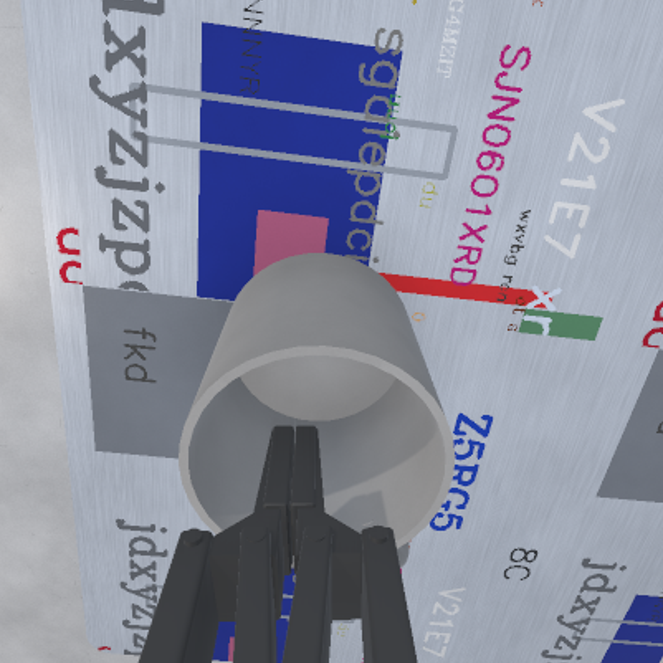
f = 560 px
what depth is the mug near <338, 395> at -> 10.7 inches
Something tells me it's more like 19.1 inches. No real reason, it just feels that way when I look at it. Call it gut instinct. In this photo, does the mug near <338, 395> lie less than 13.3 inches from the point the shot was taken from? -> yes
